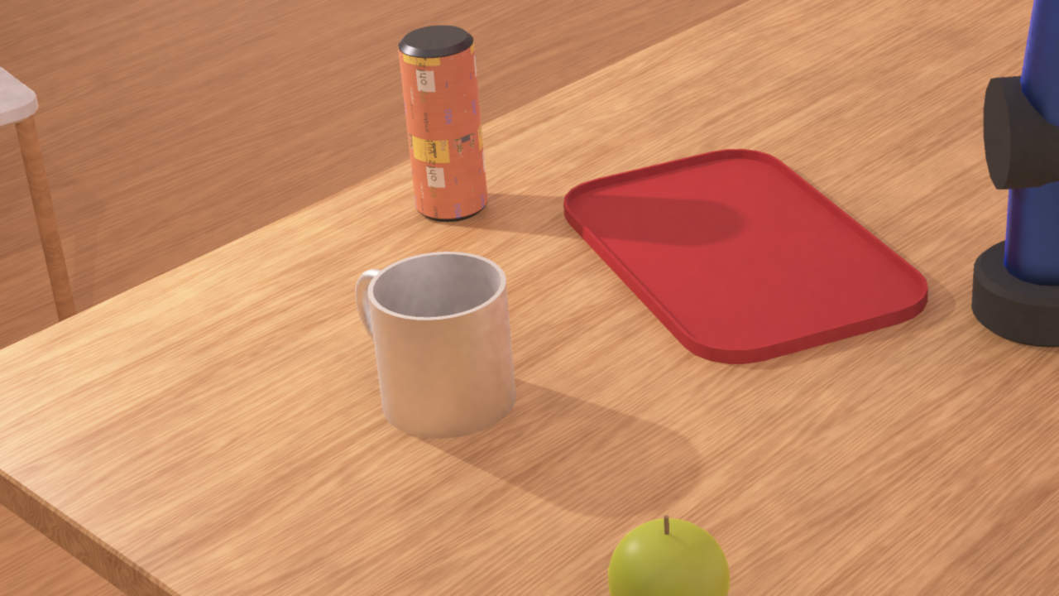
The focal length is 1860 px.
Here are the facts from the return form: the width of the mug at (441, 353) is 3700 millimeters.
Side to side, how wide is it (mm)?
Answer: It looks closer to 80 millimeters, so I'd double-check that 3700 millimeters.
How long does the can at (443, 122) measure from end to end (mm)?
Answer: 140 millimeters.
